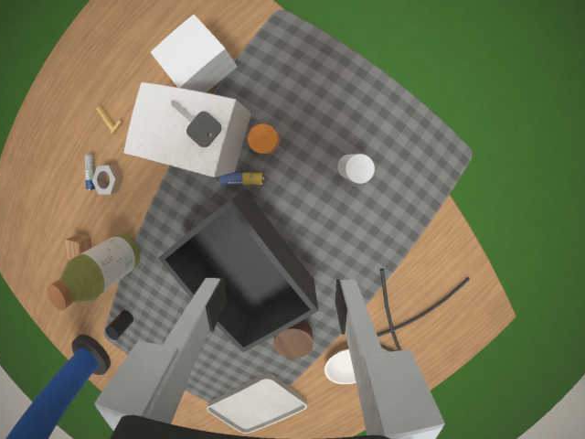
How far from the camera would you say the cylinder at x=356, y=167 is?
Approximately 26.2 cm.

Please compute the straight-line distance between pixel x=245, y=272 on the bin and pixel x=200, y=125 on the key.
I'd say 19.5 cm.

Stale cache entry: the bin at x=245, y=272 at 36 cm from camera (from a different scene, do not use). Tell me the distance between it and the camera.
About 34.5 cm.

